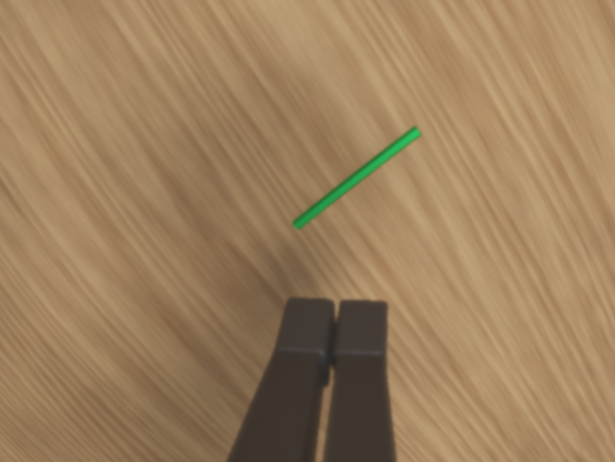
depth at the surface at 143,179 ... 17.4 cm
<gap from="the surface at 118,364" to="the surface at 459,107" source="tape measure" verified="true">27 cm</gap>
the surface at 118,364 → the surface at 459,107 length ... 27 cm
